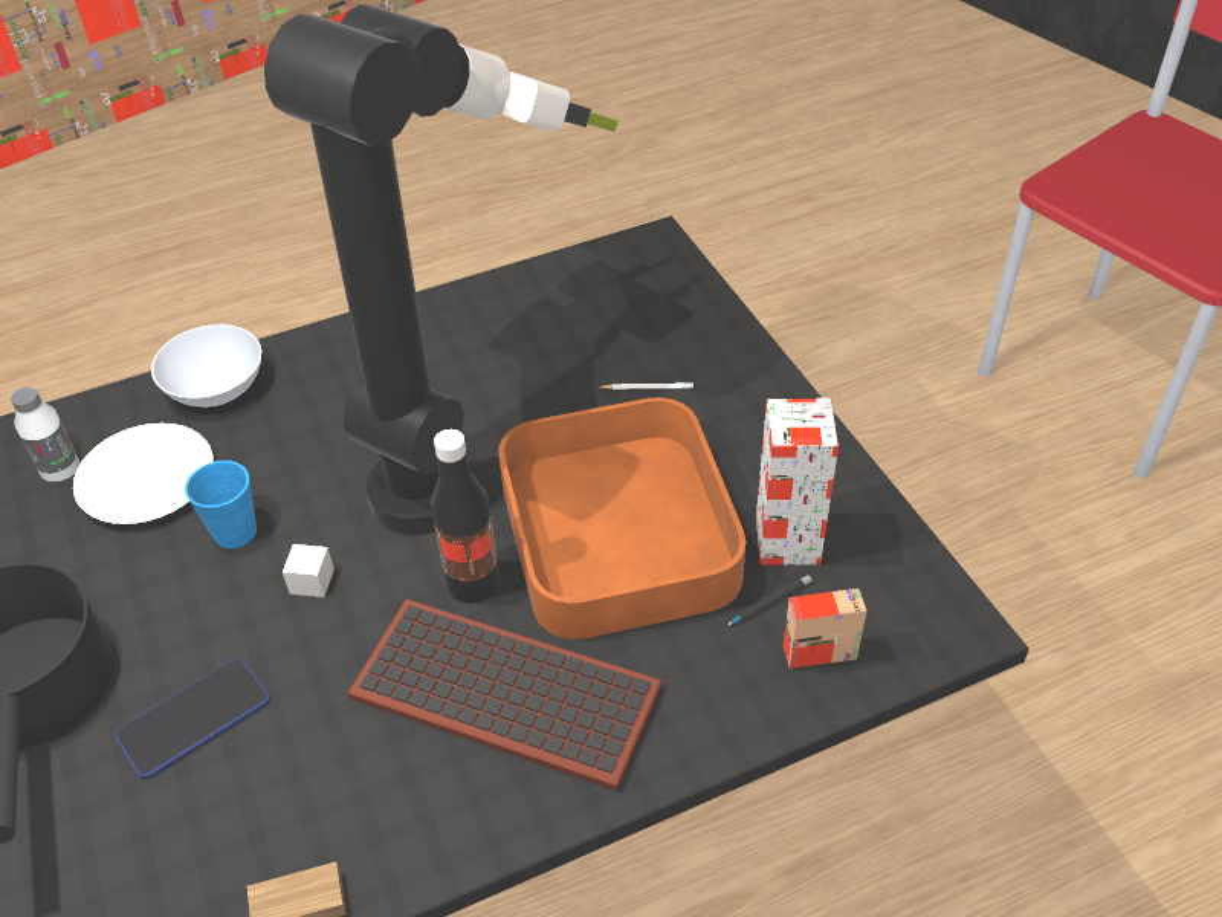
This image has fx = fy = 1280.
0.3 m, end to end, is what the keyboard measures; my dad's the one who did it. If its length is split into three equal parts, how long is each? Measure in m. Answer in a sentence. That would be 0.1 m.
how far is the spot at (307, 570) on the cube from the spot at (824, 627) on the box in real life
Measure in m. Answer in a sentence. I get 0.56 m.
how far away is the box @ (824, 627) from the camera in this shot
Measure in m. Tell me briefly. 1.31 m from the camera.
